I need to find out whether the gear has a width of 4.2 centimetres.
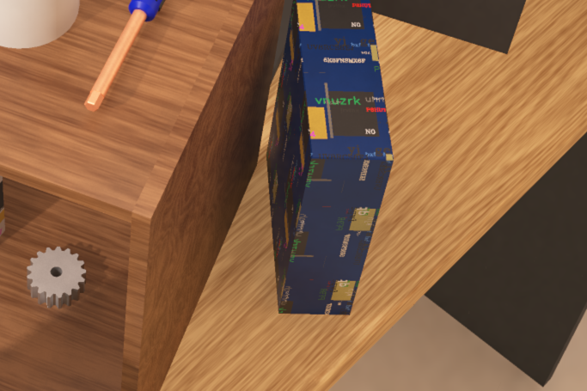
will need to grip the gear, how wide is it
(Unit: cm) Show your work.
Depth ≈ 119.2 cm
Edge pixels: (27, 277), (85, 277)
Span in pixels = 85 − 27 = 58 px
Focal length ≈ 1500 px
Actual span = depth × span in pixels / focal length = 119.2 × 58 / 1500 = 4.6 cm
